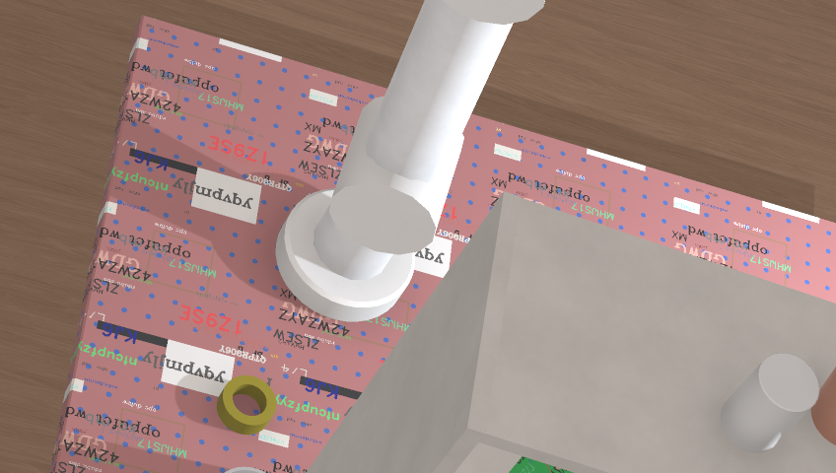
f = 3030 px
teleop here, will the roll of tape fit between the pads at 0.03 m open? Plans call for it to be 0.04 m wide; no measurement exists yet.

no

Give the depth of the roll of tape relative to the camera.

2.7 m

